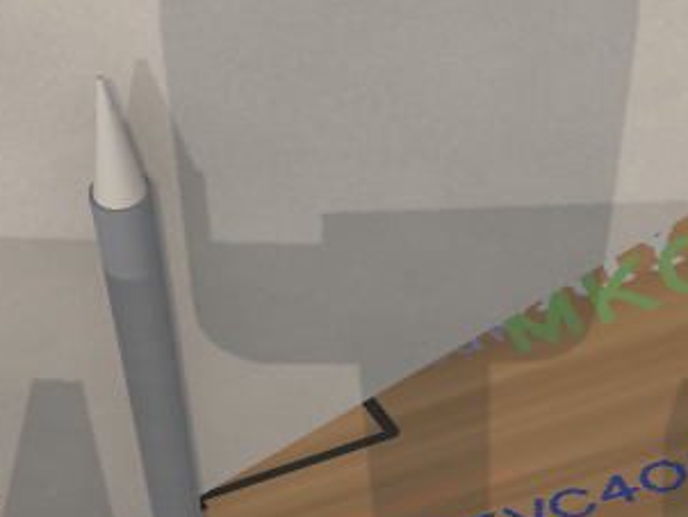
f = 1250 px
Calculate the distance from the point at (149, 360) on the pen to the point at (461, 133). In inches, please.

2 in

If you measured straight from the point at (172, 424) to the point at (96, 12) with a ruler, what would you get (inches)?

2.5 in

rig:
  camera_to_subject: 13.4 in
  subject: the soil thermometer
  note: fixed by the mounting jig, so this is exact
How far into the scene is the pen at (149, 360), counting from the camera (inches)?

6.3 in

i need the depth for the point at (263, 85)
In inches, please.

5.5 in

